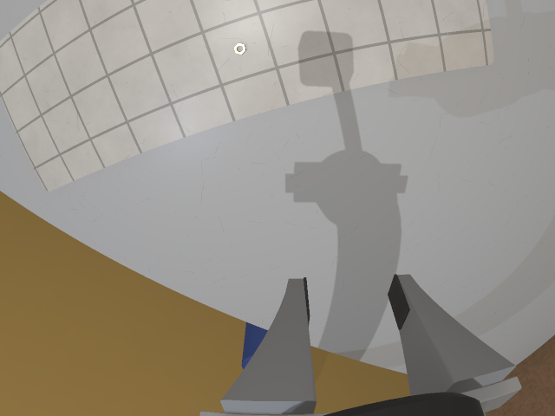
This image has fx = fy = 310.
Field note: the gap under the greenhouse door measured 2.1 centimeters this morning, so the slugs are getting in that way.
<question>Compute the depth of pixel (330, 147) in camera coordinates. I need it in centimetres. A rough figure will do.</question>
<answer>Approx. 32 centimeters</answer>
